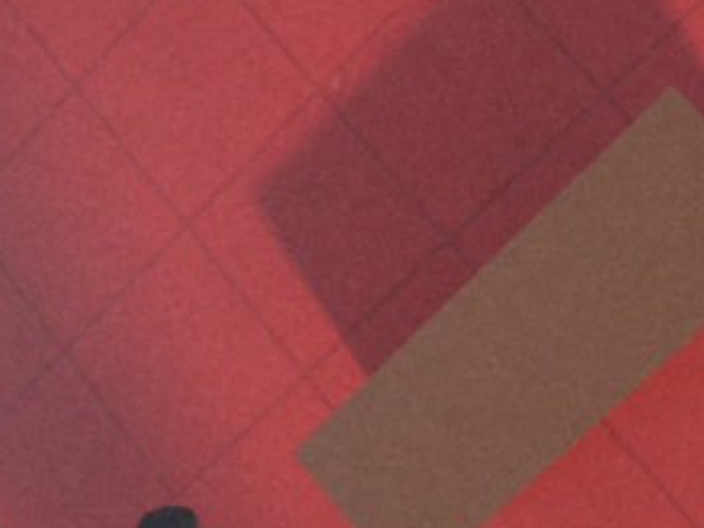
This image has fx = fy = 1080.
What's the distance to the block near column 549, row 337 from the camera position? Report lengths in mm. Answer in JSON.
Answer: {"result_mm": 198}
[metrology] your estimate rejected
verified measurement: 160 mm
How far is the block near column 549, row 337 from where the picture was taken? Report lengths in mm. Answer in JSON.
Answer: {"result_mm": 160}
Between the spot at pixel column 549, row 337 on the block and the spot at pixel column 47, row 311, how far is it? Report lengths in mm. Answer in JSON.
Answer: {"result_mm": 132}
